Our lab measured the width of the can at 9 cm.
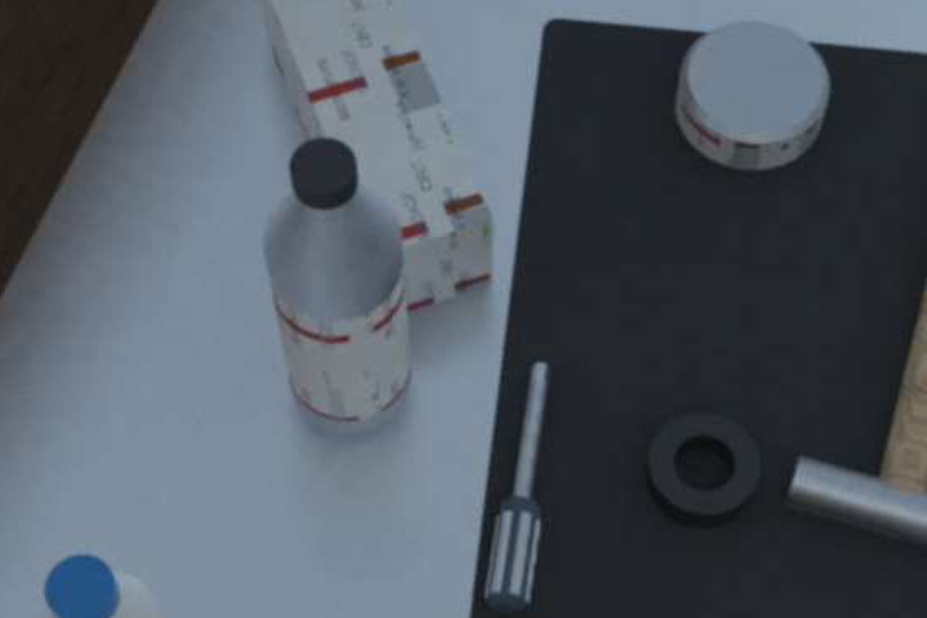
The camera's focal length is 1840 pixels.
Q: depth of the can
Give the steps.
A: Real span ≈ 9.0 cm (from the question)
Edge pixels: (678, 83), (823, 108)
Span in pixels = √((823 − 678)² + (108 − 83)²) = 147 px
Distance = focal length × real span / span in pixels = 1840 × 9.0 / 147 = 112.7 cm
